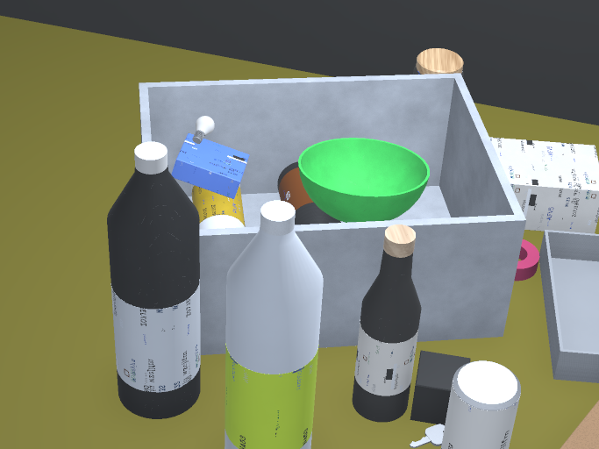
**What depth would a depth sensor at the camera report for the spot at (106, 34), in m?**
The spot at (106, 34) sits about 1.97 metres away.

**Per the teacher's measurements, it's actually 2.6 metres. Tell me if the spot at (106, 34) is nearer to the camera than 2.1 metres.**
Nope.

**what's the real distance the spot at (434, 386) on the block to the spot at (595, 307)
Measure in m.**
0.38 metres

